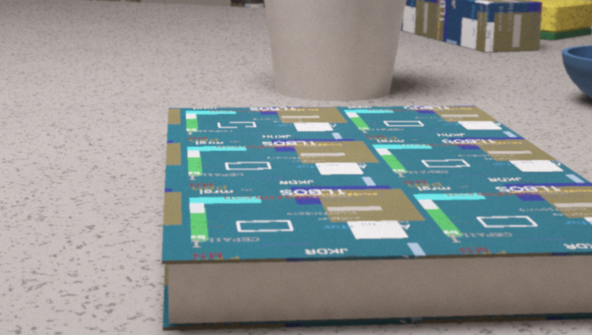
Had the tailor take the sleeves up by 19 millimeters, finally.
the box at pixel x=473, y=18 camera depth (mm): 749
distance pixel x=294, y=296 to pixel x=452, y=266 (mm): 39
